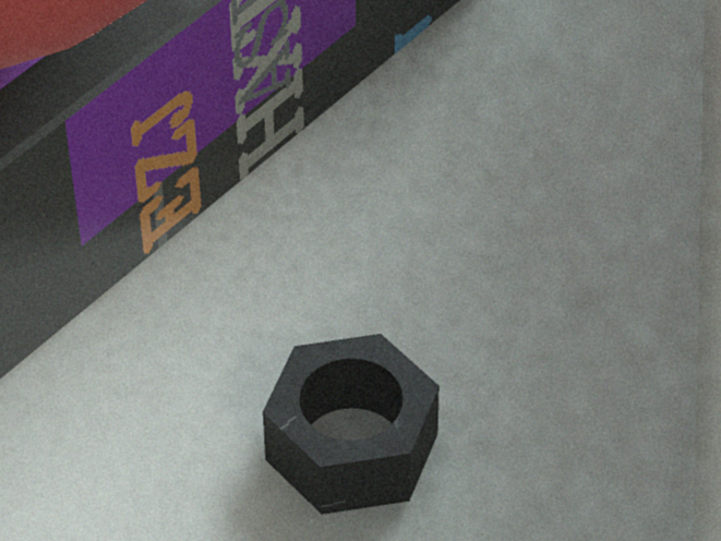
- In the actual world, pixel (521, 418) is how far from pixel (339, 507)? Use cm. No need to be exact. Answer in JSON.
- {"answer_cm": 3}
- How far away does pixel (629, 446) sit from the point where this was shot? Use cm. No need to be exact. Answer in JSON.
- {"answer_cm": 33}
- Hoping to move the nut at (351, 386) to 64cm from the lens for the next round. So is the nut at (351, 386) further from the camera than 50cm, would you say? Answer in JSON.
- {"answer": false}
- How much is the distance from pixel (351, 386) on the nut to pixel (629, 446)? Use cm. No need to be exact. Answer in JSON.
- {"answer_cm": 4}
